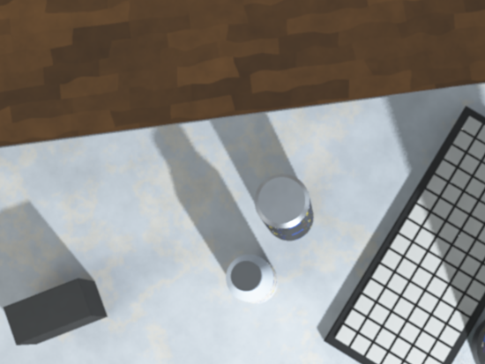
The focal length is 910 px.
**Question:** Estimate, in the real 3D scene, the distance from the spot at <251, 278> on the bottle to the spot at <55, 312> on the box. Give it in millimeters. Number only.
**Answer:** 211

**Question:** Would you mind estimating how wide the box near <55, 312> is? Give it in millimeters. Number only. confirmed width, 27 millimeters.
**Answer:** 27

